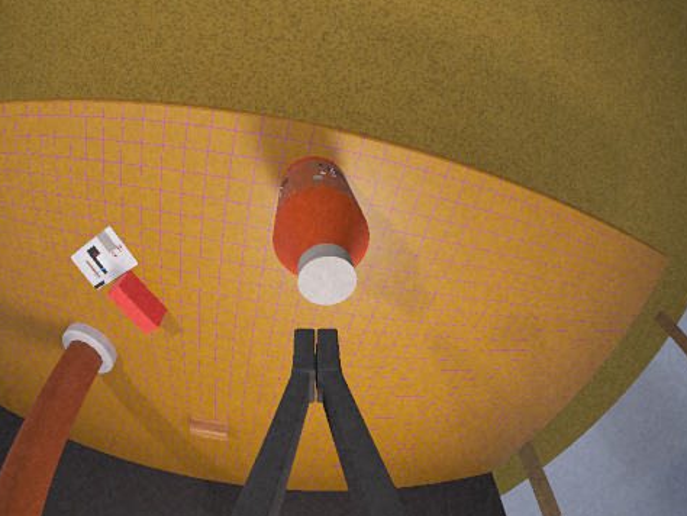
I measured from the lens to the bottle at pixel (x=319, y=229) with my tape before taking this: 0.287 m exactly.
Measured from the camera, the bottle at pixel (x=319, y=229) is 0.287 m away.
